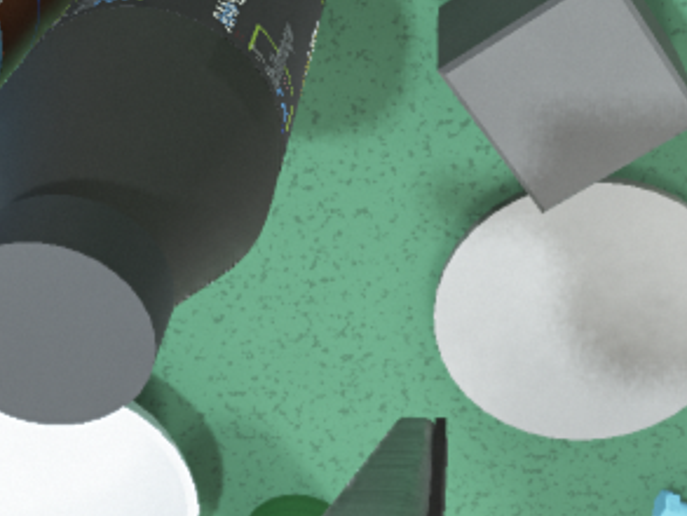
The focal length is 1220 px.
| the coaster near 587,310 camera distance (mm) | 341 |
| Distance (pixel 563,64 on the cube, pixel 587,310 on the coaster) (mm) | 100 |
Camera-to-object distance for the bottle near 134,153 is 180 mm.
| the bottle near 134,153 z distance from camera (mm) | 180 |
